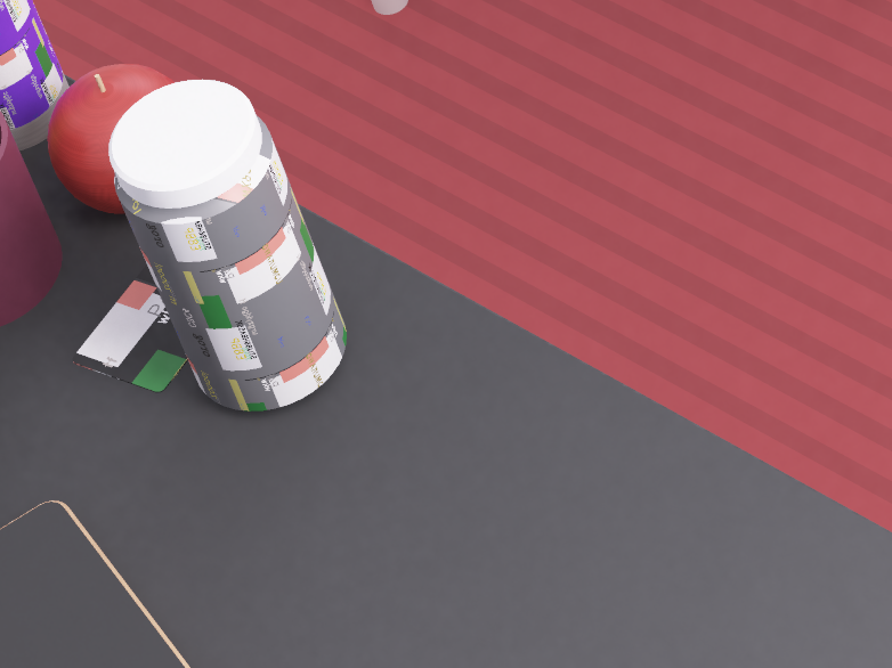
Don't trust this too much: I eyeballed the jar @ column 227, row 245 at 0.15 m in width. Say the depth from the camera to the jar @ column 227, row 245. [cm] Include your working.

True span ≈ 7.1 cm
Edges: (153, 276), (301, 213)
Span in pixels = √((301 - 153)² + (276 - 213)²) = 161 px
Focal length ≈ 4890 px
Distance from the camera = focal length · true span / span in pixels = 4890 · 7.1 / 161 = 215.6 cm
